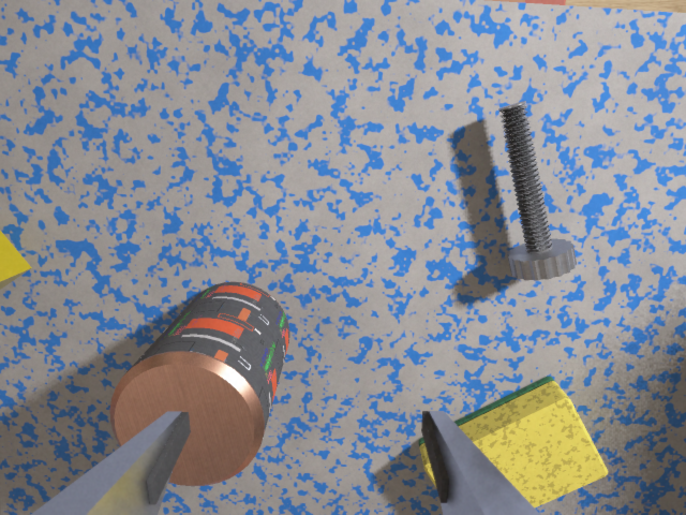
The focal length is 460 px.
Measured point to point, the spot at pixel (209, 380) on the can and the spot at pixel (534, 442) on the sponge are 8.8 inches apart.
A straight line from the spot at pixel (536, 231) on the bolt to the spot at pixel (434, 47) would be 4.9 inches long.
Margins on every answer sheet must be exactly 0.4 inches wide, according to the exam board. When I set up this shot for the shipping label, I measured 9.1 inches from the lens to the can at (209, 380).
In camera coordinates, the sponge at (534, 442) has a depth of 13.4 inches.
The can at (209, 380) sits 9.1 inches from the camera.
